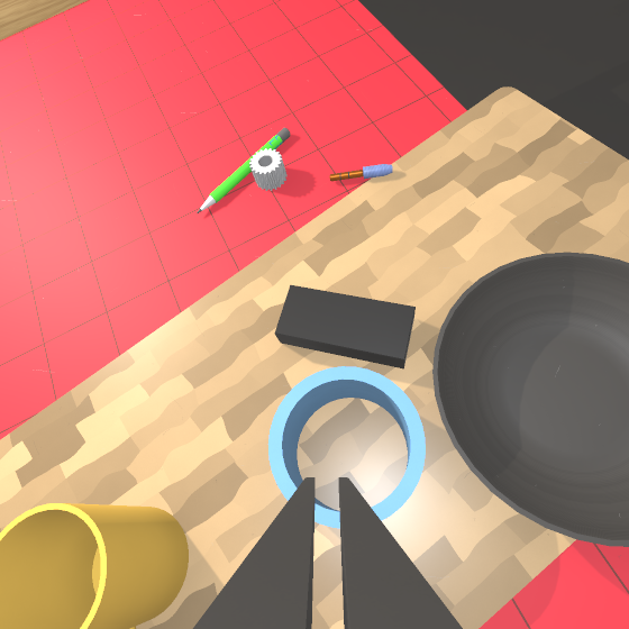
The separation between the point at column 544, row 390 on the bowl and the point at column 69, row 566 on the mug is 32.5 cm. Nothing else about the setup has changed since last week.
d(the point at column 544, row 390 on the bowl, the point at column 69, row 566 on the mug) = 32.5 cm
